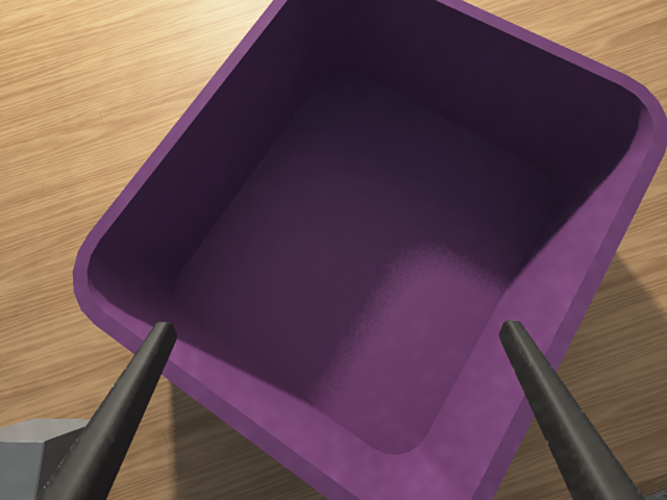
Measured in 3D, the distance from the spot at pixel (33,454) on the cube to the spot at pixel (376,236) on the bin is 23 centimetres.
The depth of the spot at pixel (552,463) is 22 centimetres.
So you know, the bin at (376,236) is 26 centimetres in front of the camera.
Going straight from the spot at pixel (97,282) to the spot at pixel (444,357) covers 21 centimetres.
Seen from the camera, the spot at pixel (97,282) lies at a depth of 18 centimetres.
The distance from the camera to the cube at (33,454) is 19 centimetres.
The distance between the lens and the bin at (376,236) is 26 centimetres.
